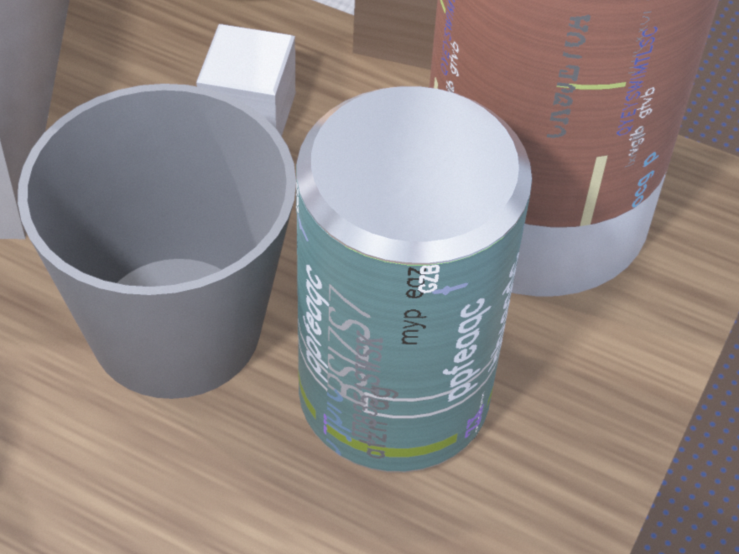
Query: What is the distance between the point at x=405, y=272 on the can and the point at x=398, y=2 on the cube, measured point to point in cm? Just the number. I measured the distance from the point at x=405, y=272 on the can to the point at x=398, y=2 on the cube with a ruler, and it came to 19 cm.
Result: 19
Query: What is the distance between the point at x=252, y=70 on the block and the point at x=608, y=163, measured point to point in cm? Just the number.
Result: 13.2
